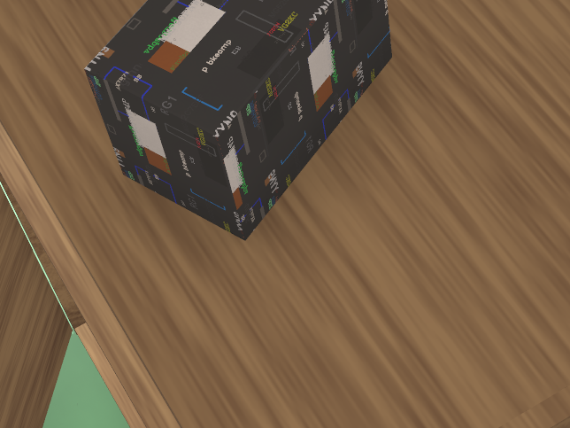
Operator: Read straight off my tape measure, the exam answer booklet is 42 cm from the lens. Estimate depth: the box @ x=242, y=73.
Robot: 57.4 cm
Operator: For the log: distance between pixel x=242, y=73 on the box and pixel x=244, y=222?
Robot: 7 cm
